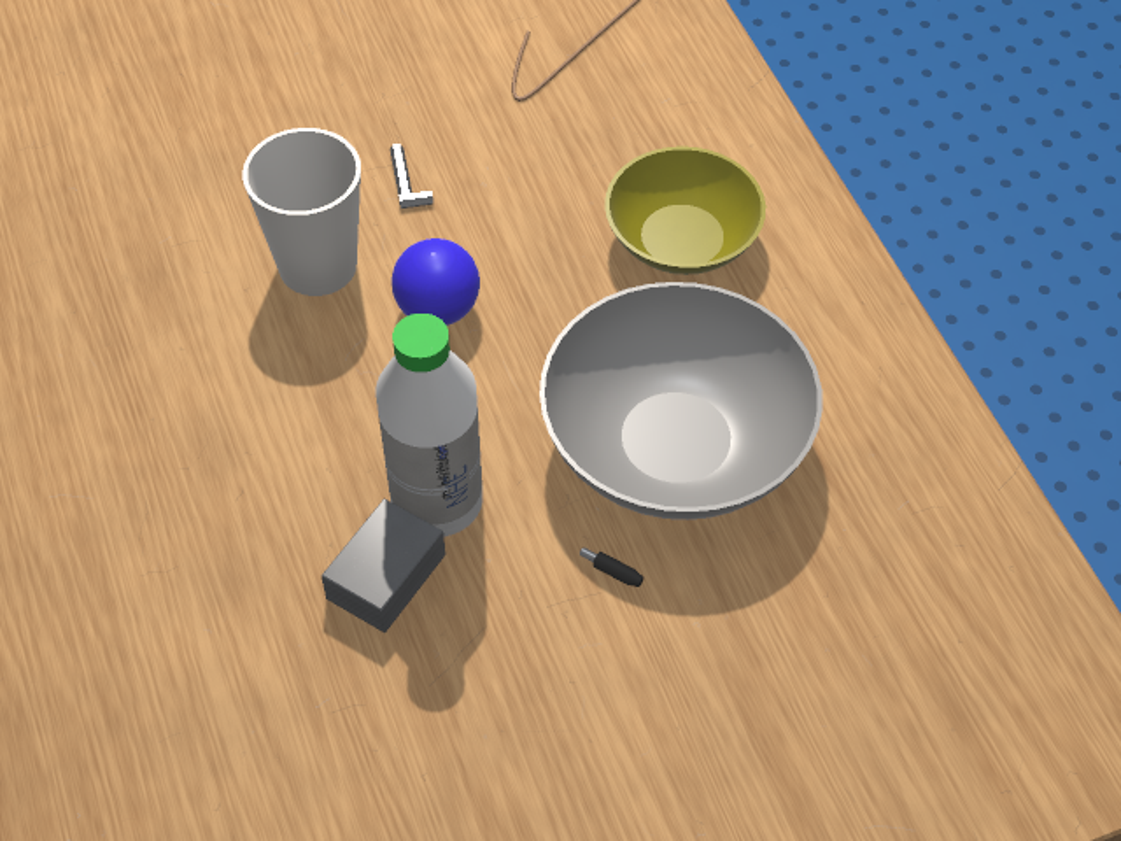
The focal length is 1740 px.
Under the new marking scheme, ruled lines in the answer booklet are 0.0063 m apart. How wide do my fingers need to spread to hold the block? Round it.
0.07 m
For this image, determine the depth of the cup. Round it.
1.14 m
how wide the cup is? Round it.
0.06 m
